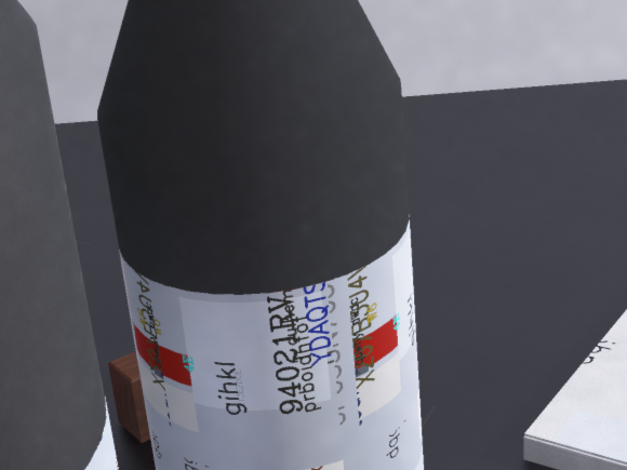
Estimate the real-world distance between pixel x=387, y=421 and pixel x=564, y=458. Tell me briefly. ~160 mm
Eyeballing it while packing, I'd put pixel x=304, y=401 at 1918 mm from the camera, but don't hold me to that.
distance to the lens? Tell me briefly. Around 318 mm.
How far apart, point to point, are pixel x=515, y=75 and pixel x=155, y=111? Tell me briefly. 613 mm or so.
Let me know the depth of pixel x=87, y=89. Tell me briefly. The camera is 883 mm from pixel x=87, y=89.
